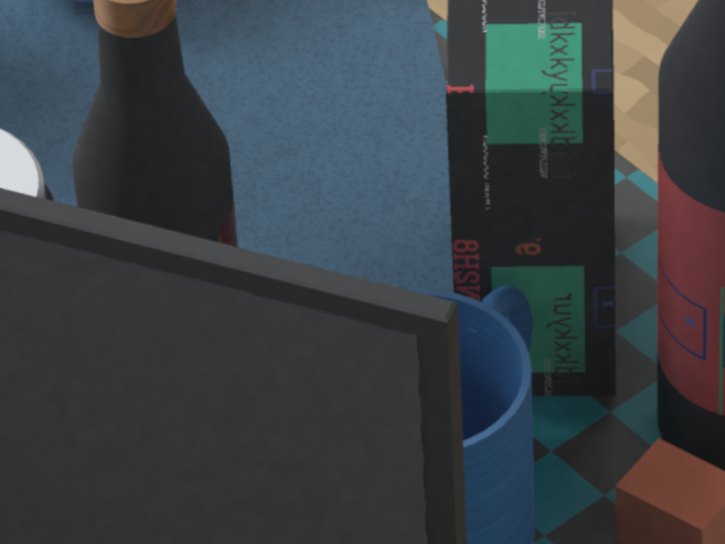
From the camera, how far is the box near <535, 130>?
Around 1.79 m.
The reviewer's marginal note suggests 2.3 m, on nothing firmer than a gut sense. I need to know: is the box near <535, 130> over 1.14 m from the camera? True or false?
True.
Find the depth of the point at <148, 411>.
Around 1.36 m.
